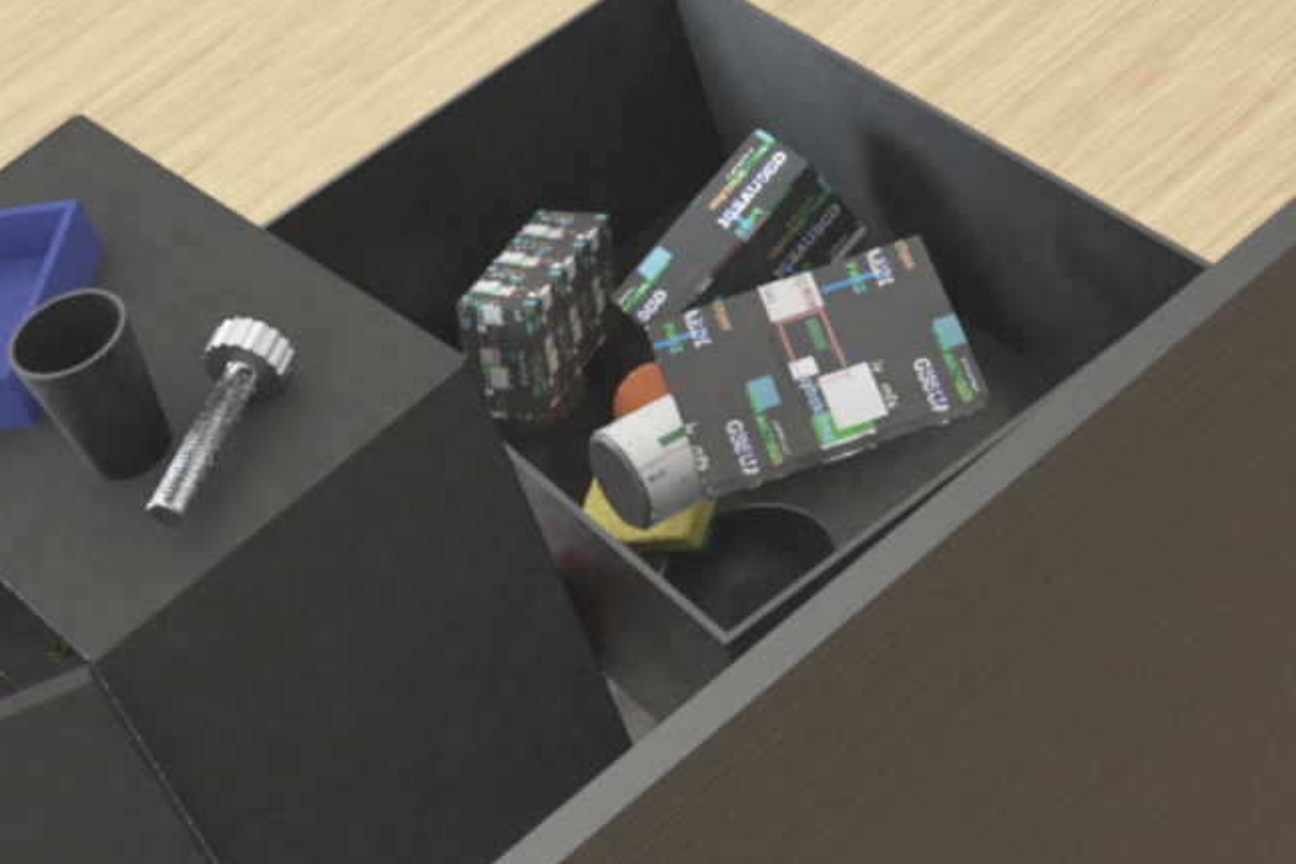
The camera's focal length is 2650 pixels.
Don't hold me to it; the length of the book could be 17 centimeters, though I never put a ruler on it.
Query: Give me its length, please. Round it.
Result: About 19 centimeters
